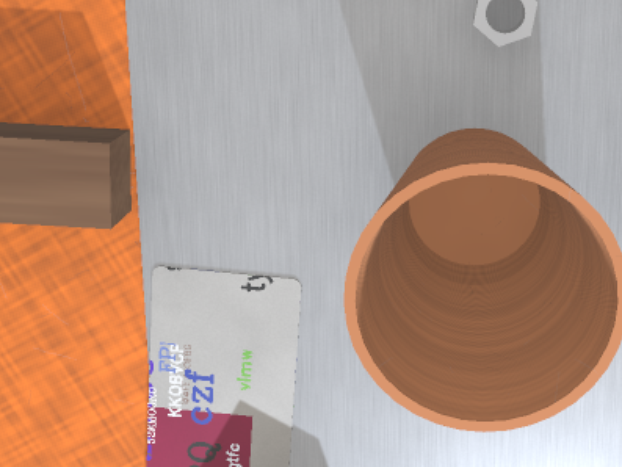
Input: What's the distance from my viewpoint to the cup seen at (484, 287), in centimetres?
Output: The cup seen at (484, 287) sits about 35.3 cm away.
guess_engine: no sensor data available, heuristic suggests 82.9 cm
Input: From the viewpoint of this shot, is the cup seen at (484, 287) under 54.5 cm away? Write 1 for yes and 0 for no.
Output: 1
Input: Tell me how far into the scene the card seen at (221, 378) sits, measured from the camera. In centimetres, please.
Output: 39.8 cm from the camera.
